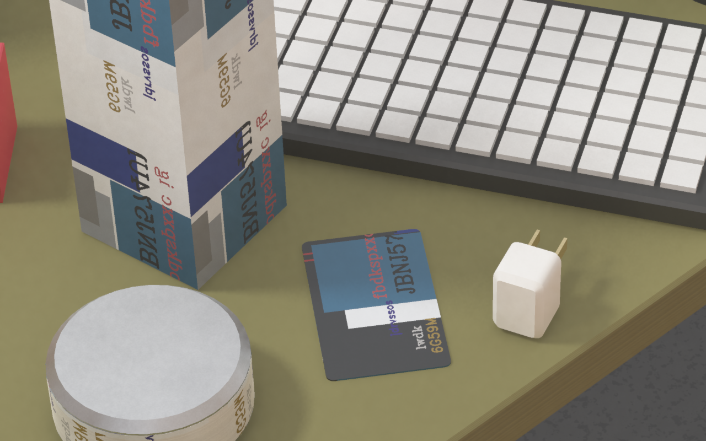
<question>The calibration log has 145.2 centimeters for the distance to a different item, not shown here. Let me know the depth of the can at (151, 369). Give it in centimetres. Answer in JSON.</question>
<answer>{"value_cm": 105.6}</answer>
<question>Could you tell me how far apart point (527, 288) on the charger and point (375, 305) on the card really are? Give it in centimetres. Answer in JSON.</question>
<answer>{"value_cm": 7.5}</answer>
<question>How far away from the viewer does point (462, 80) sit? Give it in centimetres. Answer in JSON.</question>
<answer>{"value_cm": 121}</answer>
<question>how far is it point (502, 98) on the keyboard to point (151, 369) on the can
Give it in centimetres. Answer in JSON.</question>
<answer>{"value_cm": 24.1}</answer>
